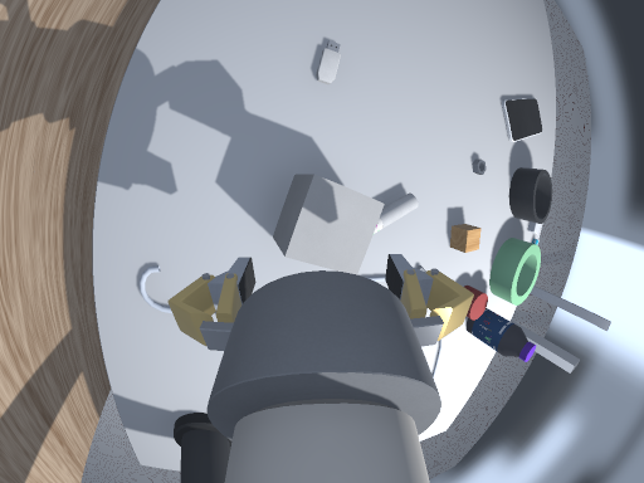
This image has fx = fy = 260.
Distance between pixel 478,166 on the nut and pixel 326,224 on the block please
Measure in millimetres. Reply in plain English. Roughly 246 millimetres.
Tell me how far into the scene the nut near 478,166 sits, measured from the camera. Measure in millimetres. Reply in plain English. Depth: 289 millimetres.
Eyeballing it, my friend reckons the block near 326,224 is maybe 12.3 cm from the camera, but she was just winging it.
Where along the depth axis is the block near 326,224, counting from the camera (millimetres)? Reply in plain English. About 184 millimetres from the camera.
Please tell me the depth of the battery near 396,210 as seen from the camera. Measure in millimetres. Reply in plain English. Estimated at 252 millimetres.
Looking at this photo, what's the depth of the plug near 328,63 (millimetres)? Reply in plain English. 203 millimetres, roughly.
